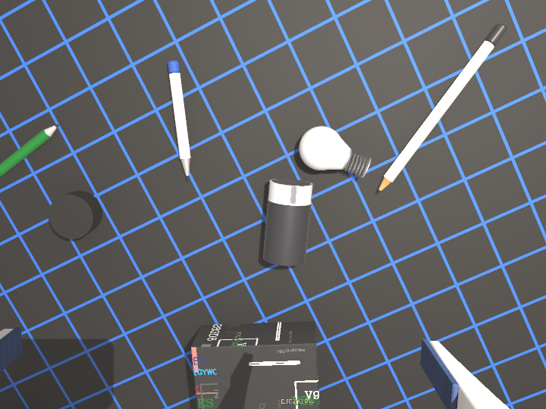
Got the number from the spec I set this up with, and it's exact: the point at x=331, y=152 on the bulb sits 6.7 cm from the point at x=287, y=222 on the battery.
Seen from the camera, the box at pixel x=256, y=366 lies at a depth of 44.4 cm.
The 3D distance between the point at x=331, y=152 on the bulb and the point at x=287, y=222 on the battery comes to 6.7 cm.
